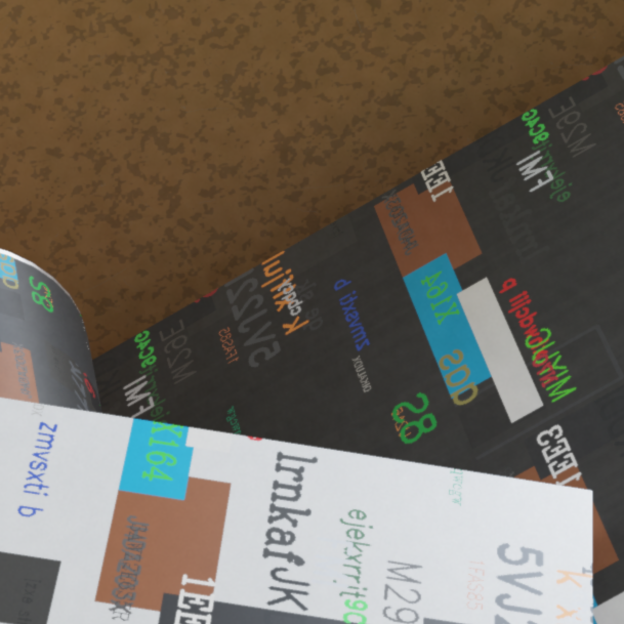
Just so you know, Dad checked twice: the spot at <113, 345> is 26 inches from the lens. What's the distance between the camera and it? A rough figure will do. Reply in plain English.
In camera coordinates, the spot at <113, 345> has a depth of 26 inches.
